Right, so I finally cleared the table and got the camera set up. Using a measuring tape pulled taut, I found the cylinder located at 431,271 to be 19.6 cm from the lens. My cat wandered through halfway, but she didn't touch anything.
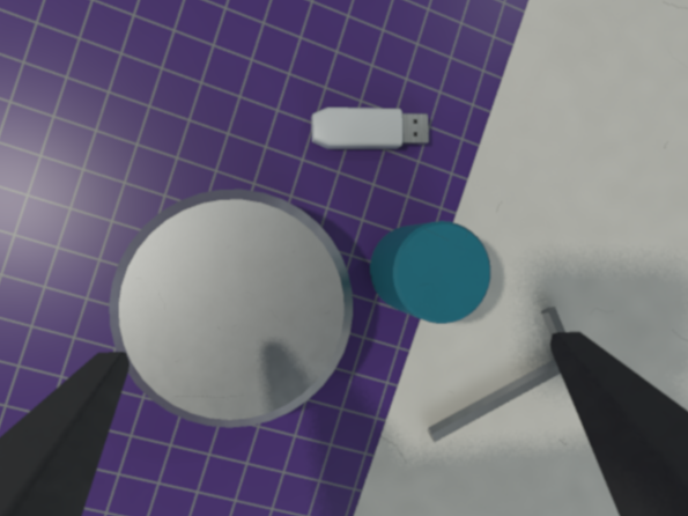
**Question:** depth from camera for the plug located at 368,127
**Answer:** approx. 22.2 cm

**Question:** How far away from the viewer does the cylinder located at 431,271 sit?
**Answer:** 19.6 cm

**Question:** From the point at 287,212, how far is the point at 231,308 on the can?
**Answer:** approx. 3.9 cm

